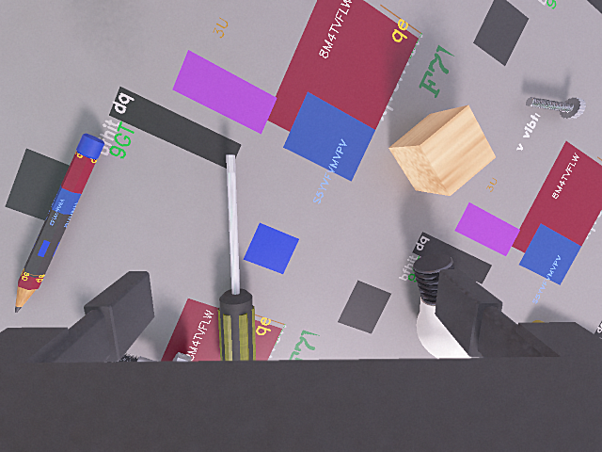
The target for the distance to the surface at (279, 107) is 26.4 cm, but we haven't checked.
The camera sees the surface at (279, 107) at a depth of 19.2 cm.
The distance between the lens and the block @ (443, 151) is 18.1 cm.
